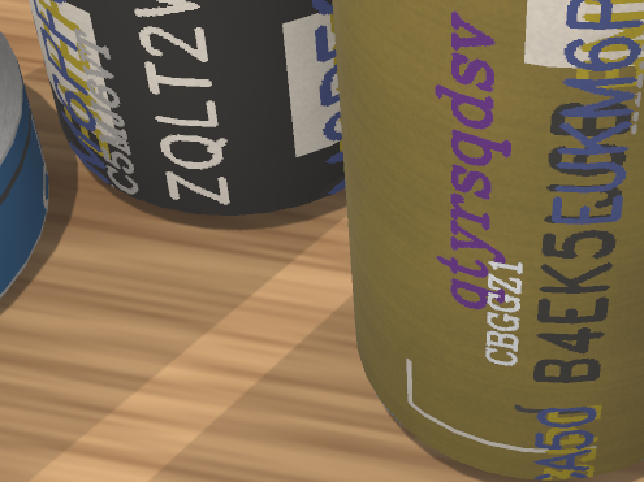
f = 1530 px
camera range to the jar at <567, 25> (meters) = 0.182
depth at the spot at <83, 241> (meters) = 0.308
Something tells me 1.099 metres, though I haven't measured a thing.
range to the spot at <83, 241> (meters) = 0.308
